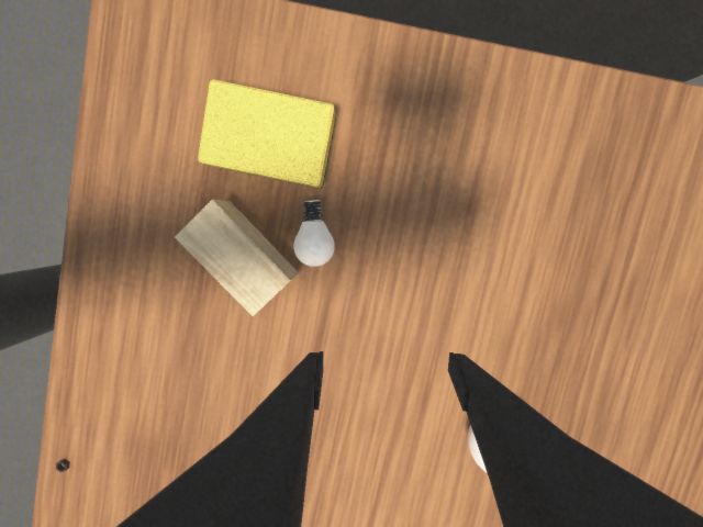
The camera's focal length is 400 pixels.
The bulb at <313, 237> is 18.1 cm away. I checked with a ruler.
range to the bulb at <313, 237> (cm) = 18.1
